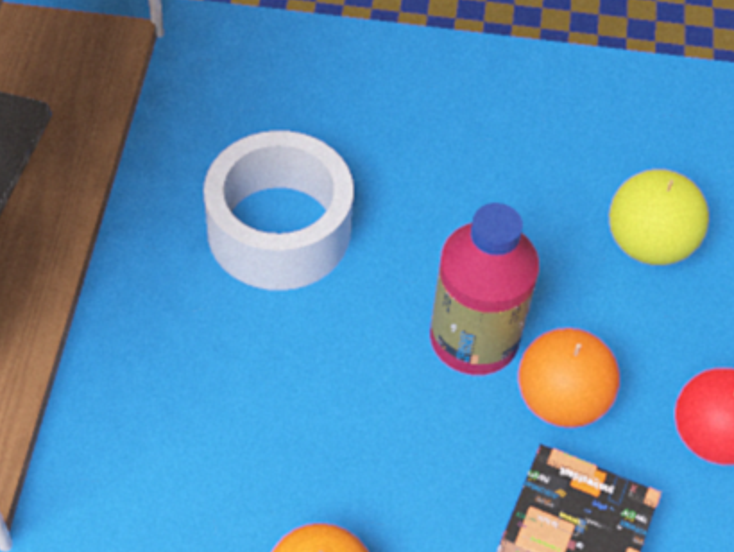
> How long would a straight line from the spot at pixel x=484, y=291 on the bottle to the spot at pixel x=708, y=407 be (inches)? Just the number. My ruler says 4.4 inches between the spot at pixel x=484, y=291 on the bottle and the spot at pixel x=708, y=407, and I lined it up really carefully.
4.4
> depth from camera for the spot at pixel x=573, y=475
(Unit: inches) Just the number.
24.5
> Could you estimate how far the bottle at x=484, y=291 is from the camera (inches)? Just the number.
24.4
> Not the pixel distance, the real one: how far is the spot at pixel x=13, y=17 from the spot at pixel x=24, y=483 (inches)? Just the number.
11.2
